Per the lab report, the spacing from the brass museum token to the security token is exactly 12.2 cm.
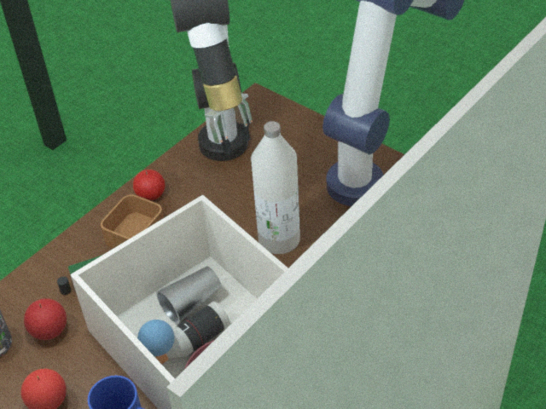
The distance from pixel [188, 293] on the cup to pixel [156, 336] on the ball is 14.1 cm.
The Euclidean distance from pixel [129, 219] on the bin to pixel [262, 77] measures 174.6 cm.
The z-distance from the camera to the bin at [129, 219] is 197 cm.
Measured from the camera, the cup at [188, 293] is 173.4 cm away.
